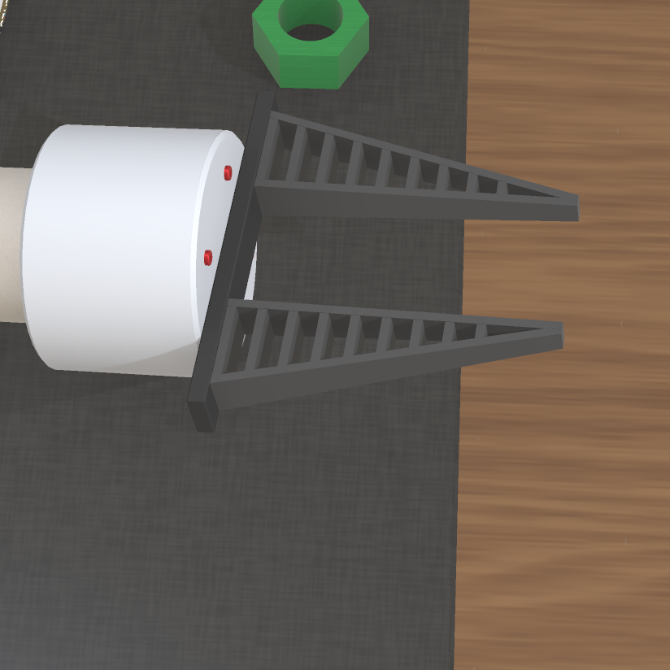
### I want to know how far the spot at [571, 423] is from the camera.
60.8 inches

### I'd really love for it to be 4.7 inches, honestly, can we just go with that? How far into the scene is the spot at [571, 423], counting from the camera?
60.8 inches

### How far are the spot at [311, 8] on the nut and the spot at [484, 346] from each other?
8.8 inches

